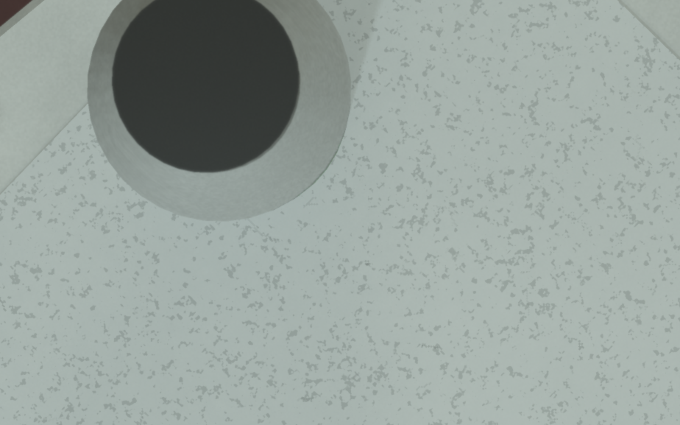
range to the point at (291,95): 33.7 cm.
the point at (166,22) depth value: 33.7 cm.
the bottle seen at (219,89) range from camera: 33.7 cm.
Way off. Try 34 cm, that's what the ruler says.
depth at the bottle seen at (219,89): 34 cm.
